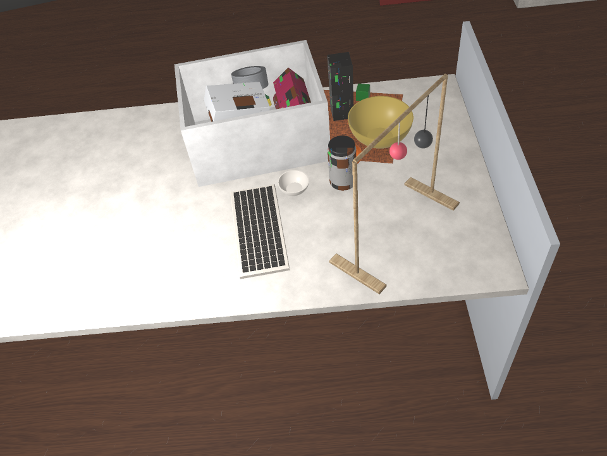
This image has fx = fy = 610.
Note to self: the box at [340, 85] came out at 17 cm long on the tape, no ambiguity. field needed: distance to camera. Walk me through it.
Real size ~ 17.0 cm (your figure)
Endpoints: (339, 53), (343, 119)
Apparent size = sqrt((343 - 339)**2 + (119 - 53)**2) = 66 px
Distance = focal length * real size / apparent size = 610 * 17.0 / 66 = 157.1 cm
